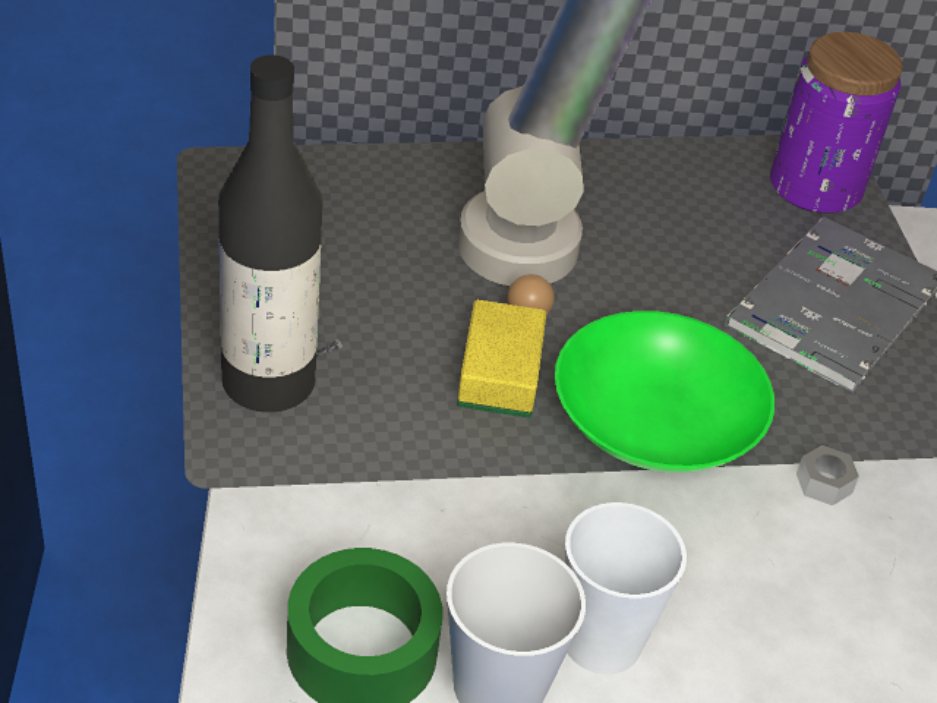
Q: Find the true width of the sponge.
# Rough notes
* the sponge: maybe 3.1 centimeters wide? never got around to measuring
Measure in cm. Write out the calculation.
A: Distance from the camera ≈ 127.6 cm
Edge pixels: (465, 353), (539, 364)
Size in the image = √((539 - 465)² + (364 - 353)²) = 75 px
Focal length ≈ 1600 px
True size = distance from the camera × size in the image / focal length = 127.6 × 75 / 1600 = 6.0 cm
